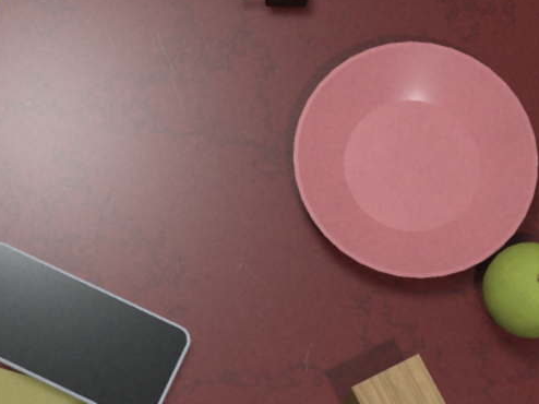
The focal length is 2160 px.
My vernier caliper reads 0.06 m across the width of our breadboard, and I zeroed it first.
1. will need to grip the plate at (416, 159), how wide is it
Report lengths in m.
0.17 m
